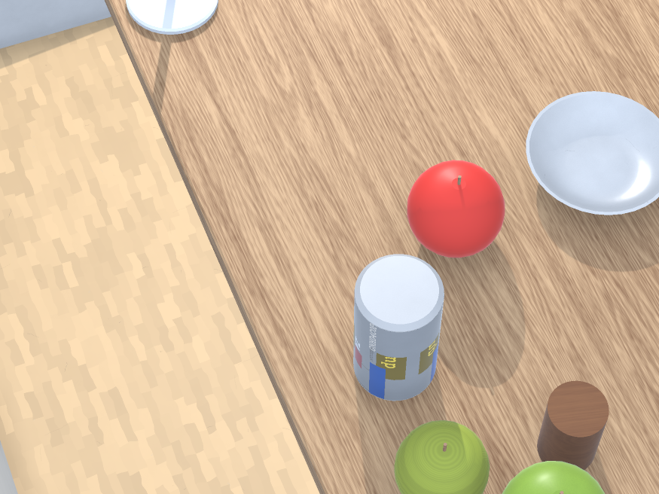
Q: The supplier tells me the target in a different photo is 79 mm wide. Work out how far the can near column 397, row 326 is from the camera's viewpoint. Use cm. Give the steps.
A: True size ≈ 6.4 cm
Edge pixels: (354, 326), (440, 327)
Size in the image = √((440 - 354)² + (327 - 326)²) = 86 px
Focal length ≈ 1500 px
Distance = focal length · true size / size in the image = 1500 · 6.4 / 86 = 111.6 cm
